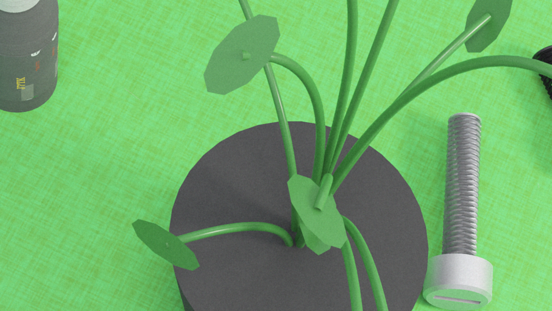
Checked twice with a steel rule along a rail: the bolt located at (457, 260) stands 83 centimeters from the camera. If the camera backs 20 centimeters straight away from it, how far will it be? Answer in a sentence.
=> Going by the figure you gave, it's 103 centimeters.
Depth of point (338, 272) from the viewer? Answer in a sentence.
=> Point (338, 272) has a depth from the camera of 73.3 centimeters.
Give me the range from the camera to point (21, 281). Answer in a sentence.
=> Measured from the camera, point (21, 281) is 83 centimeters away.
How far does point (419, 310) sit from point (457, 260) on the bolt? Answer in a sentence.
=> From point (457, 260) on the bolt to point (419, 310) it is 4.4 centimeters.
